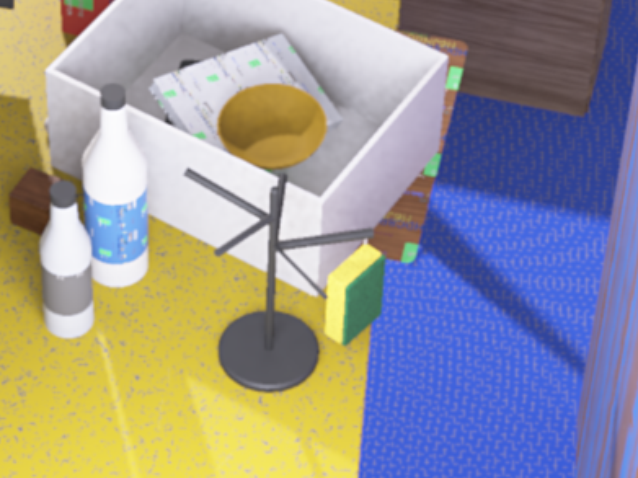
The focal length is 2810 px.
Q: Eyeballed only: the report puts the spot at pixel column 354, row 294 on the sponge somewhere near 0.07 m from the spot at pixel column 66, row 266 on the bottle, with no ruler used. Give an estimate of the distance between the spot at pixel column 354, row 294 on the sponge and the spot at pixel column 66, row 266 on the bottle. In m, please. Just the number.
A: 0.34
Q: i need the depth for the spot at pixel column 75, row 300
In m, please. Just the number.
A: 3.36
